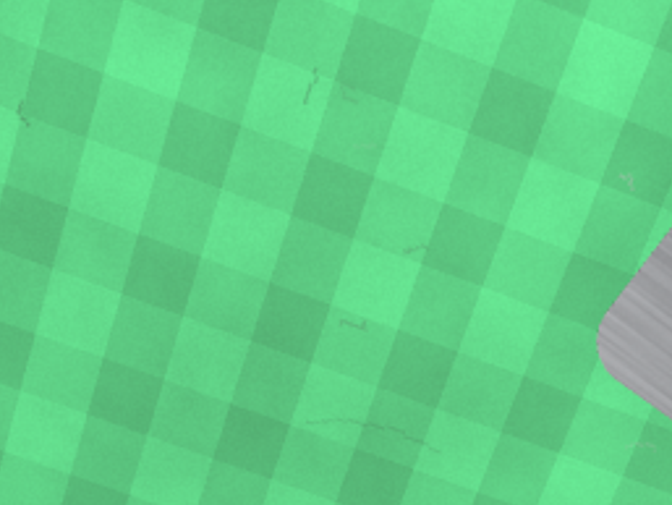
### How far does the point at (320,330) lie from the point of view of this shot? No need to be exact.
25cm

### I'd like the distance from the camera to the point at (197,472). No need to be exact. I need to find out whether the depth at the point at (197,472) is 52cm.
26cm

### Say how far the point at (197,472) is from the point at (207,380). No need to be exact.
2cm

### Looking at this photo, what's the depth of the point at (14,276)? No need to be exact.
26cm

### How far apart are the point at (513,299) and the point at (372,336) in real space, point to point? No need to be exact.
3cm

